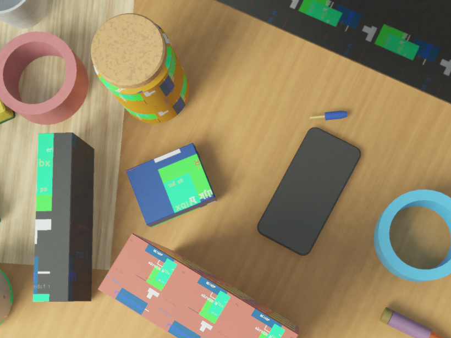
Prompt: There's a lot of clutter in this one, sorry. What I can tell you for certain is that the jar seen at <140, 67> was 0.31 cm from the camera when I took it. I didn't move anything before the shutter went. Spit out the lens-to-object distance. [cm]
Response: Roughly 71.7 cm. The 0.31 cm figure must have the wrong number or unit.

